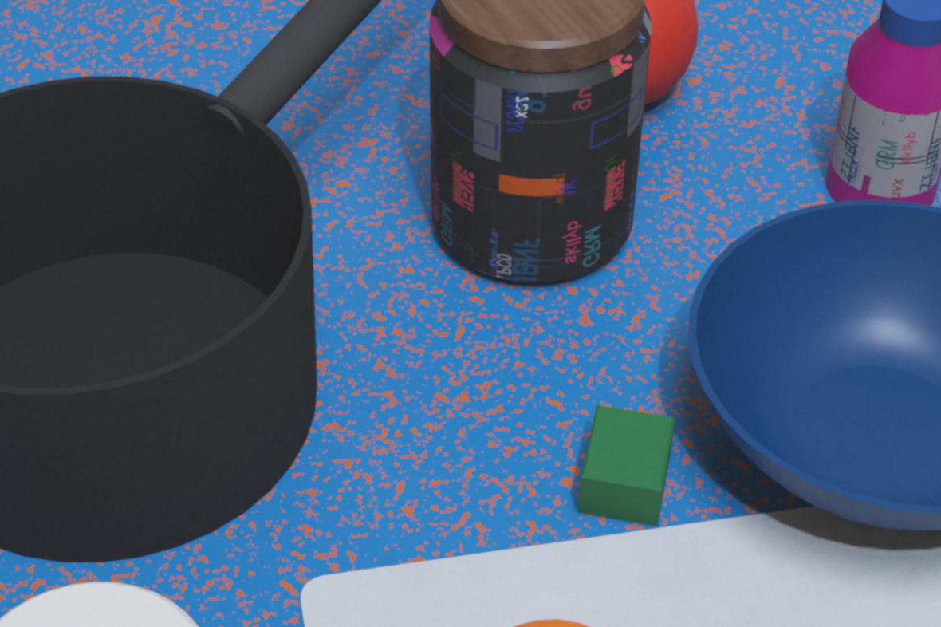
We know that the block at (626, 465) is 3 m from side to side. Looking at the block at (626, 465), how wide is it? Roughly 3 centimetres. The 3 m figure must have the wrong number or unit.
